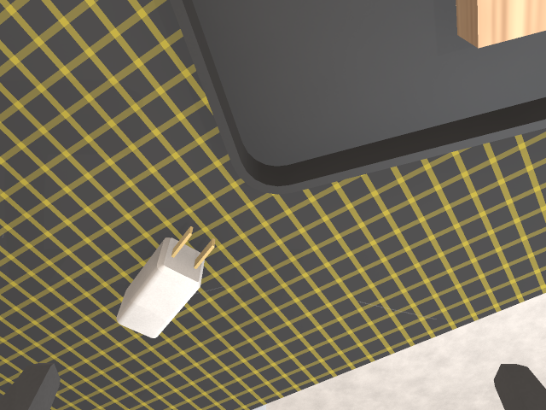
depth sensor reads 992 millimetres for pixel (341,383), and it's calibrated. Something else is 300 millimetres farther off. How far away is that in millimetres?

1292 millimetres

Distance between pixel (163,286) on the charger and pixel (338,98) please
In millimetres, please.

Around 90 millimetres

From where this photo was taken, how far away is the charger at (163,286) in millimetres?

Around 164 millimetres

